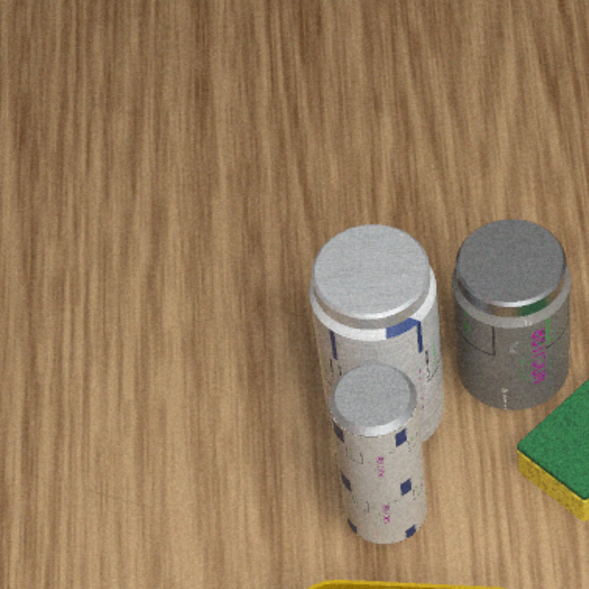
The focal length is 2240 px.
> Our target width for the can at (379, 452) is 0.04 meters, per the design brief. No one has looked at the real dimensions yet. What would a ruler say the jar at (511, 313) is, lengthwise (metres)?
Looks like 0.13 meters.
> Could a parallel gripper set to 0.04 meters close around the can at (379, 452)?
No.
